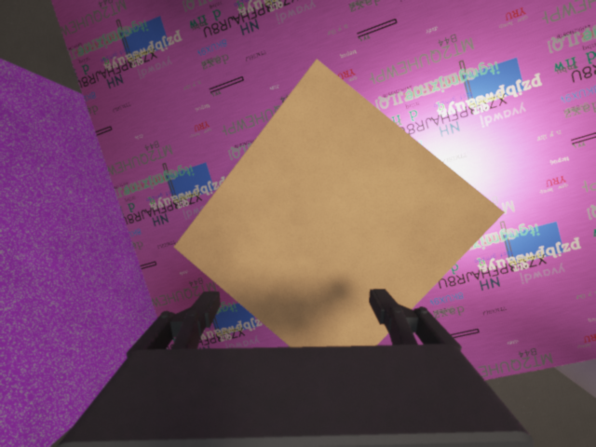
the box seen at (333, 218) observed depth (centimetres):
22
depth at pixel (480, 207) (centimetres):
21
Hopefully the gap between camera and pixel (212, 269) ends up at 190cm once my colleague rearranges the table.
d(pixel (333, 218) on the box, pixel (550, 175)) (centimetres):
22
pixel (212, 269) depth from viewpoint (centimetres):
24
